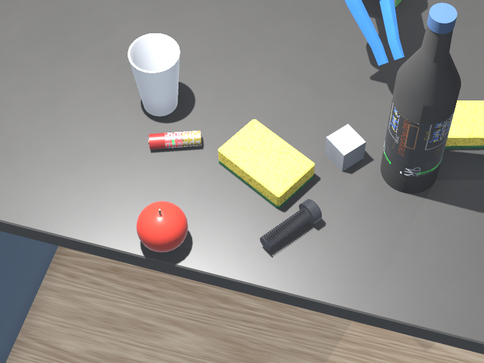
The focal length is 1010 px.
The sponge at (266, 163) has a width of 7.6 cm.
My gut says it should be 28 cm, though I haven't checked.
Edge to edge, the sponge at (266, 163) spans 7.6 cm.
